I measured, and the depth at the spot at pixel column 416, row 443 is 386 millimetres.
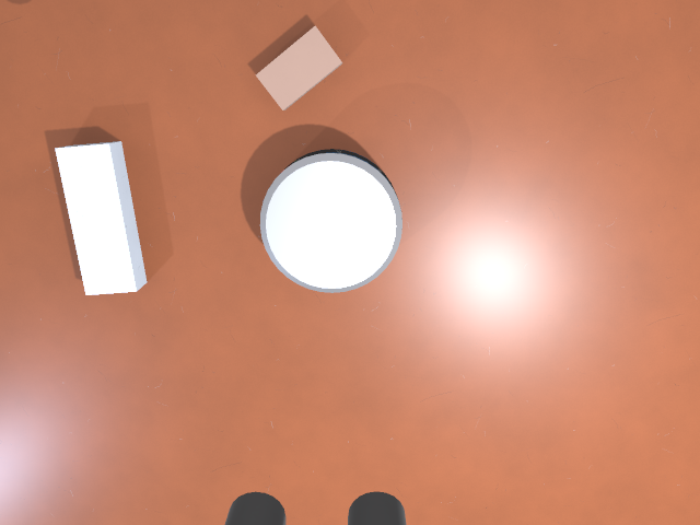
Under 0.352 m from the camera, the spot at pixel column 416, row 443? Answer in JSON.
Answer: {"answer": false}
